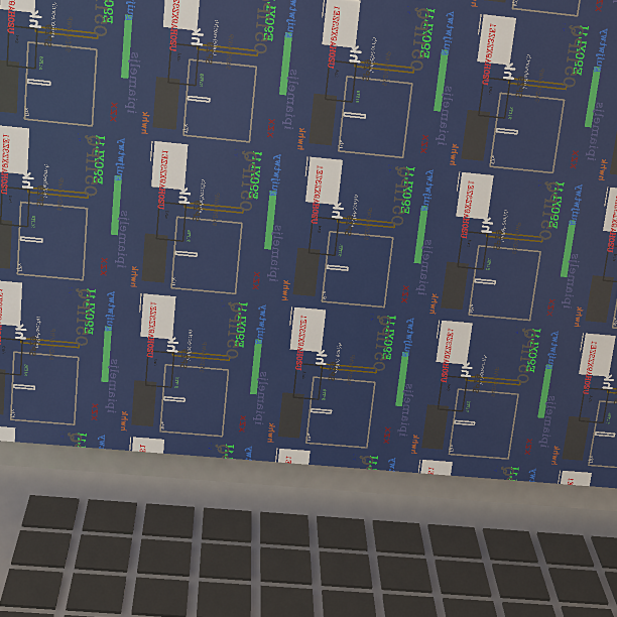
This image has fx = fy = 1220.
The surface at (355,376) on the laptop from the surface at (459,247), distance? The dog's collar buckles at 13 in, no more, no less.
roughly 2.2 in
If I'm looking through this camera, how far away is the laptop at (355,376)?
The depth is 16.3 in.
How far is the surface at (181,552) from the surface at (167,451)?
It's about 1.8 in.
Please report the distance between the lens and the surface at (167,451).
Around 16.4 in.
